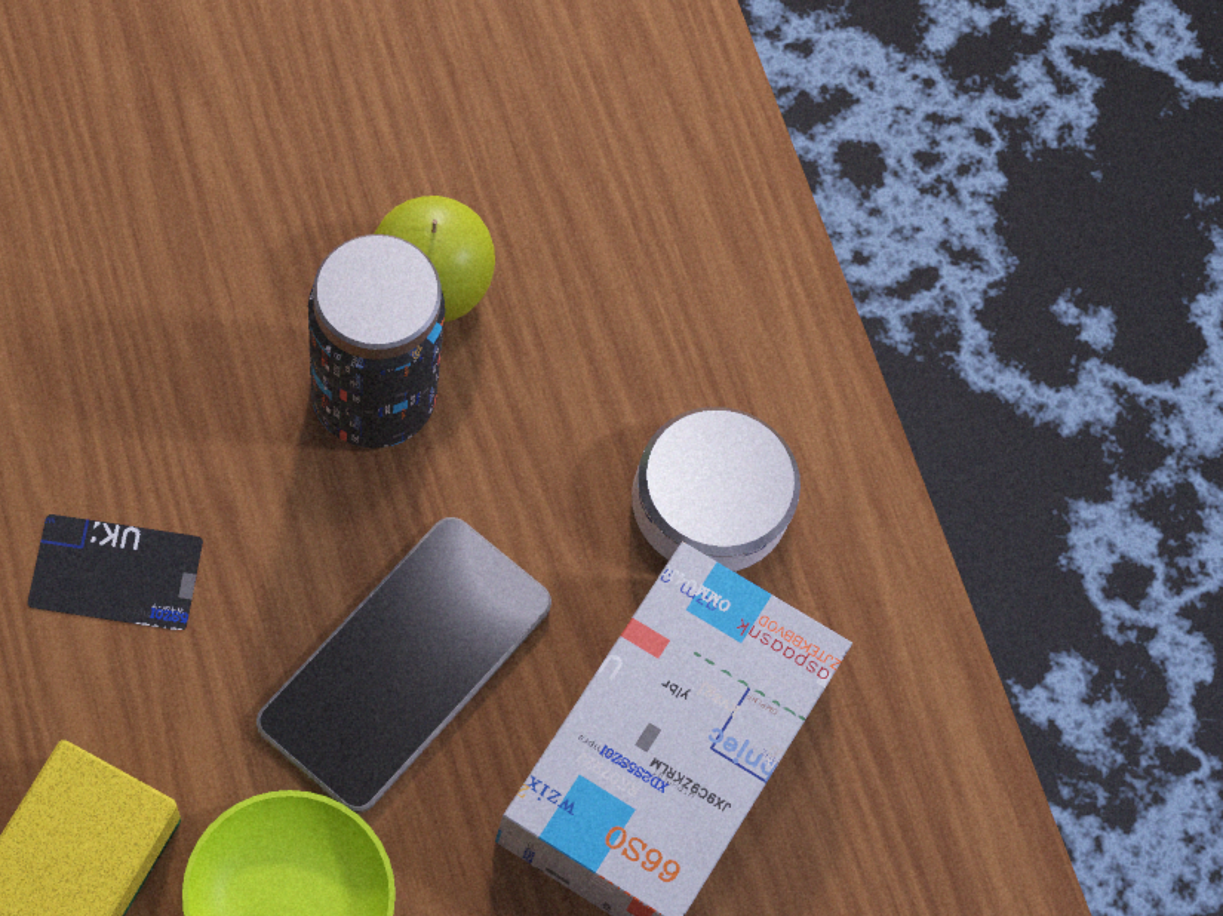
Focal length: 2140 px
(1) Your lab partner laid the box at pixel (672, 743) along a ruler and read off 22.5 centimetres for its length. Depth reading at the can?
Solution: Depth: 141.1 centimetres.
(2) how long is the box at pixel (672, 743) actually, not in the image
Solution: 22.5 centimetres end to end.
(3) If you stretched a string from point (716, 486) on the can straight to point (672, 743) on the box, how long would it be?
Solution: It comes to 19 centimetres.
